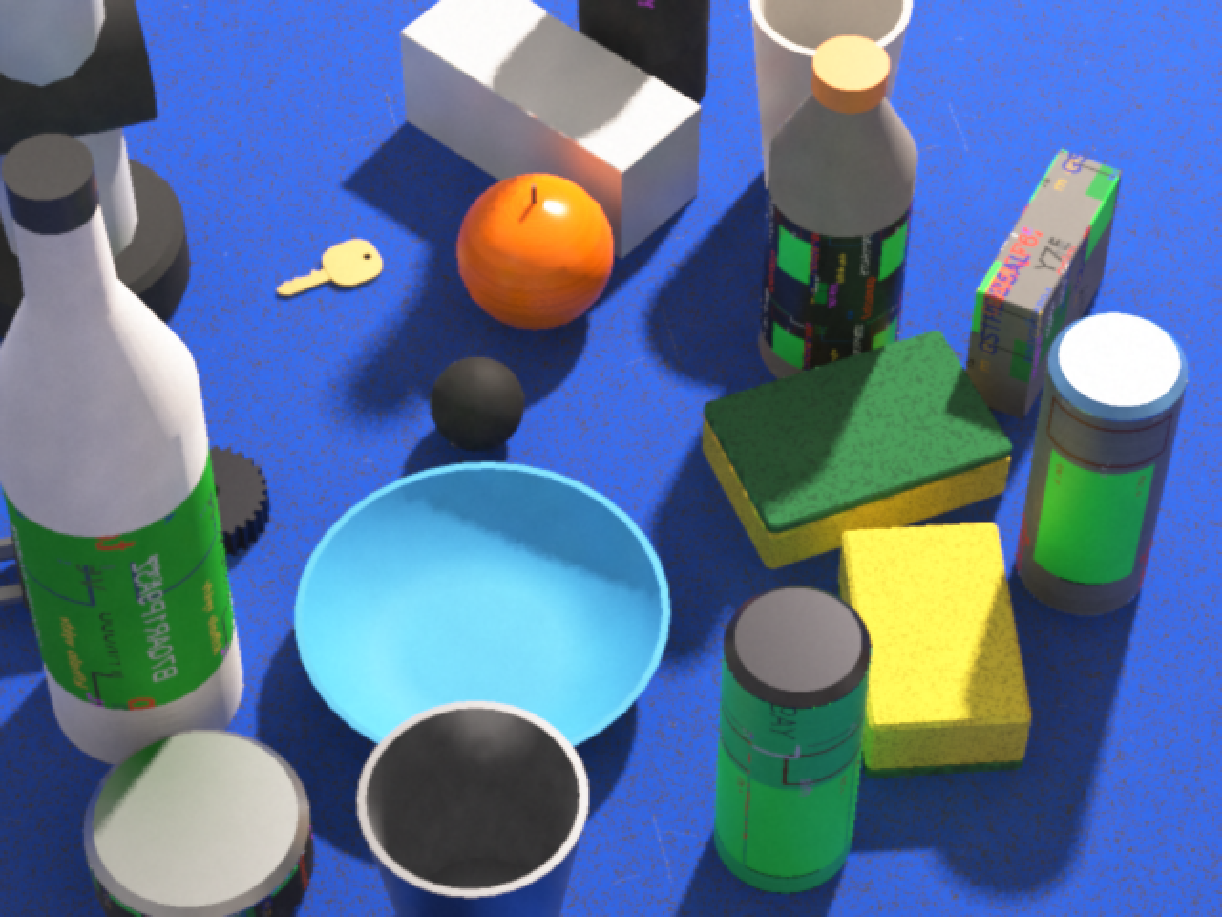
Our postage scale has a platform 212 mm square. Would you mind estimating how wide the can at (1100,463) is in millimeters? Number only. 52
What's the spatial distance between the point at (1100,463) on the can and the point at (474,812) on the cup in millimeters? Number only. 273
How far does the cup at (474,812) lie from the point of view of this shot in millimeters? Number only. 1237
